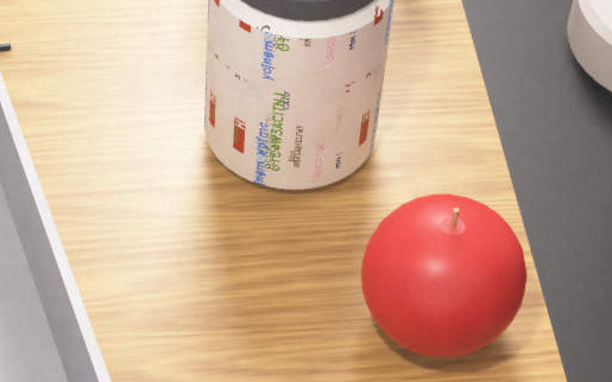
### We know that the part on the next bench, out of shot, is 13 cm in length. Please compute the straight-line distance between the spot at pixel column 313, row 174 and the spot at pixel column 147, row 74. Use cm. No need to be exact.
11

